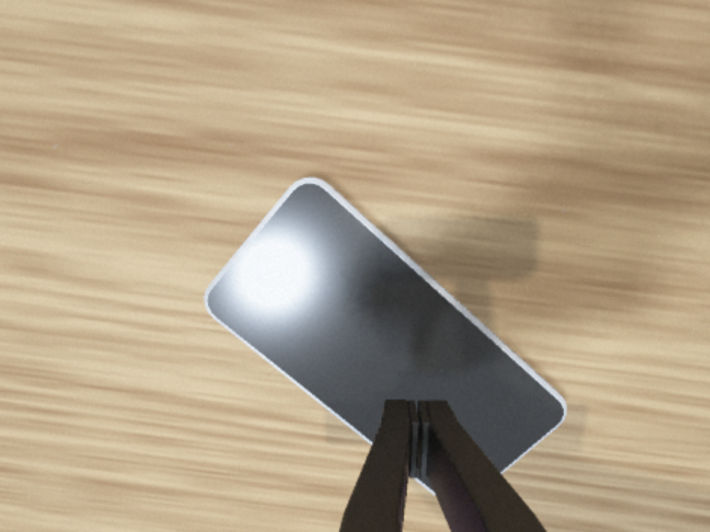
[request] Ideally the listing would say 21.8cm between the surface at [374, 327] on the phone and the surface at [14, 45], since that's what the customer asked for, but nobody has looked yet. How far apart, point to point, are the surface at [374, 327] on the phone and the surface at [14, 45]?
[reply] 18cm
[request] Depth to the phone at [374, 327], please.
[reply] 20.8cm
